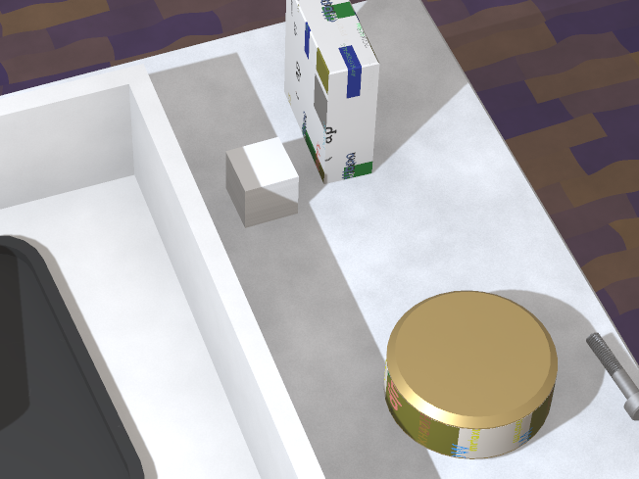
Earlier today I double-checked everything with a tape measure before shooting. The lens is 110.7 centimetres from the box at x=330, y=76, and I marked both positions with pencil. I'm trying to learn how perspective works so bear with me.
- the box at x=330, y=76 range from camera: 110.7 centimetres.
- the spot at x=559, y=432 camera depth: 107.3 centimetres.
